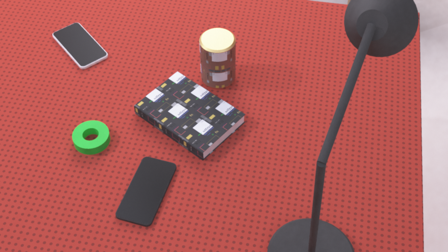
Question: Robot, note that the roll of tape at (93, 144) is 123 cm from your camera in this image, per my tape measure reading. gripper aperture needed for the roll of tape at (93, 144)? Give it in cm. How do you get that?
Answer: Distance from the camera = 123.0 cm (from the question)
Edges: (73, 142), (109, 133)
Span in pixels = sqrt((109 - 73)^2 + (142 - 133)^2) = 37 px
Focal length: about 630 px
Real span = distance from the camera * span in pixels / focal length = 123.0 * 37 / 630 = 7.2 cm
